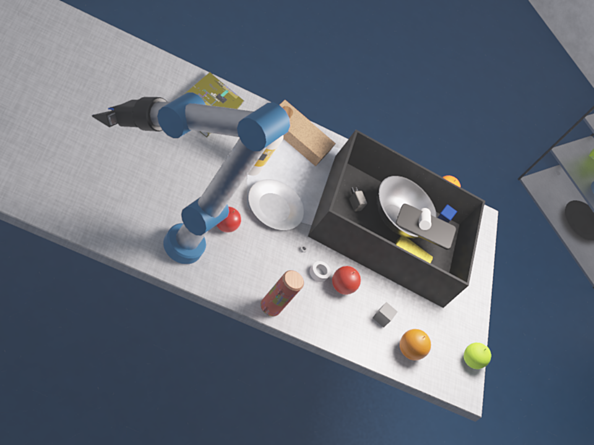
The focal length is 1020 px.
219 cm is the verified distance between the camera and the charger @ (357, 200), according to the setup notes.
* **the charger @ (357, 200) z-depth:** 219 cm
